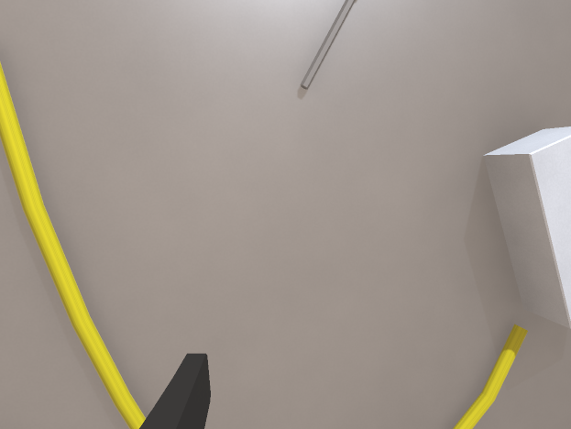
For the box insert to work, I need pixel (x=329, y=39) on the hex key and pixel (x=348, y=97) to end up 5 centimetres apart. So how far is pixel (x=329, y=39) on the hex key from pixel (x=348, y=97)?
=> 2.4 centimetres
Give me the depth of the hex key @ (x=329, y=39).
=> 16.3 centimetres
